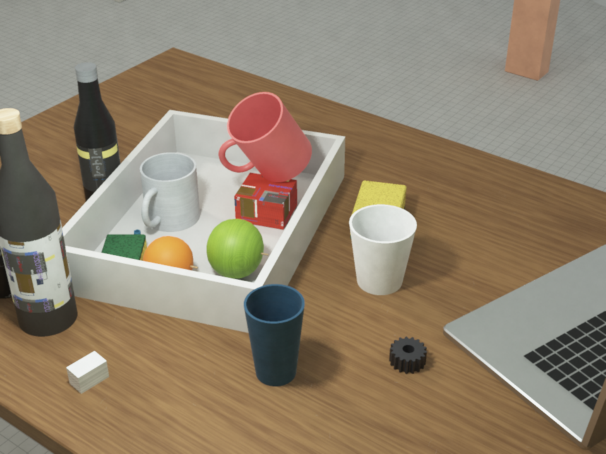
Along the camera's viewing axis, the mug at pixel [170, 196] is 1.342 m out.
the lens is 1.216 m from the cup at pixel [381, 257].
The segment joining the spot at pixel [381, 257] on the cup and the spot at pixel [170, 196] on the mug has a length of 0.332 m.
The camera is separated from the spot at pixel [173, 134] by 1.548 m.
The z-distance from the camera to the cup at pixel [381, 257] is 1.216 m.
